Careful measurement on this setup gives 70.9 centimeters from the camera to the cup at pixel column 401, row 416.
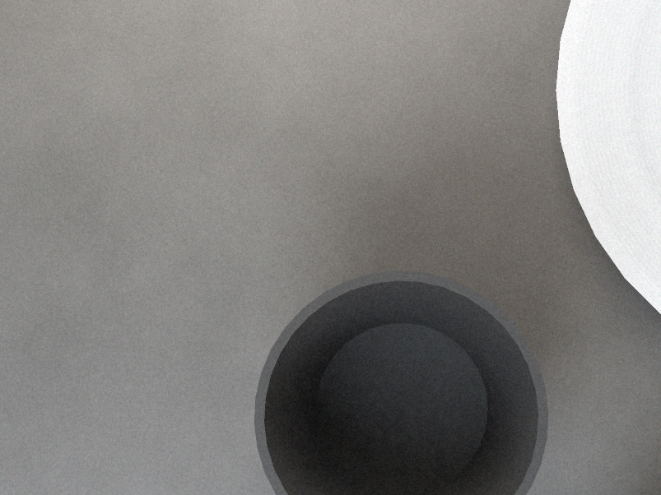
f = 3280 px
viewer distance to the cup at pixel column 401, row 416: 70.9 centimeters
